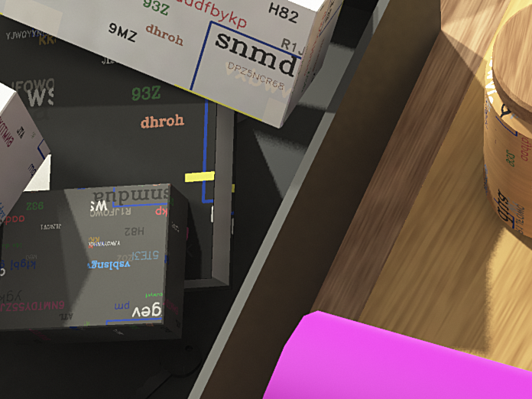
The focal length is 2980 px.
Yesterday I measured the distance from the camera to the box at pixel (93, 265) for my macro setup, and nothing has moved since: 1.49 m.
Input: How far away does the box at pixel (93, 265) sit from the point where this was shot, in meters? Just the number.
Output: 1.49
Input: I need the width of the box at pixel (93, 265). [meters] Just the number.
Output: 0.09
